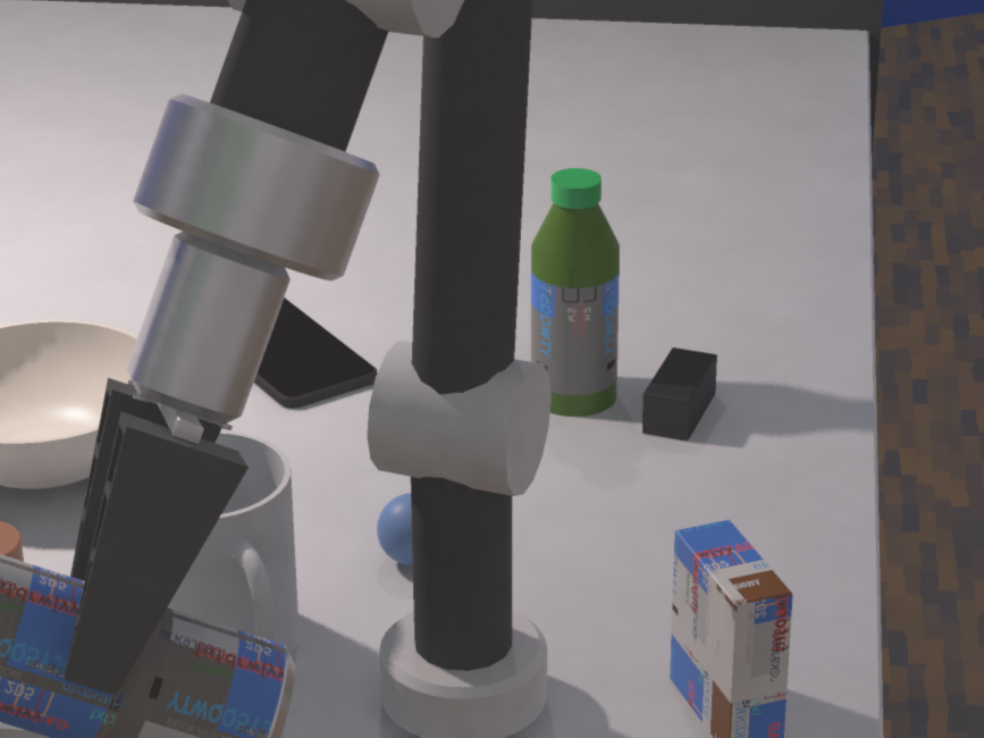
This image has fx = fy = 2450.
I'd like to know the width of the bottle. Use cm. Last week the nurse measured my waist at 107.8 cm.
5.1 cm
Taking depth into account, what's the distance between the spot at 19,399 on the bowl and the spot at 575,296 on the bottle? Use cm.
34.4 cm
